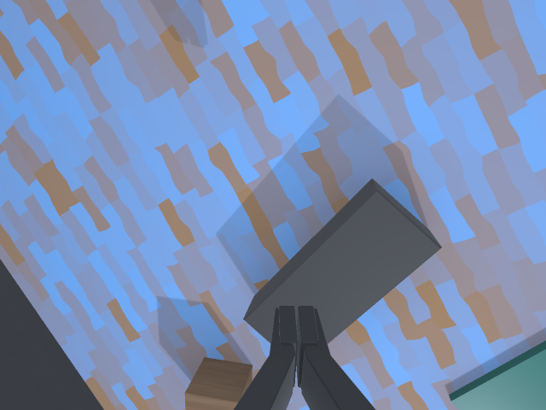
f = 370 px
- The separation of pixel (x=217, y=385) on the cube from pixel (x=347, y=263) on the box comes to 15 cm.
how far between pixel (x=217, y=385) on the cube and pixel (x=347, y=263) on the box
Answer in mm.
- 150 mm.
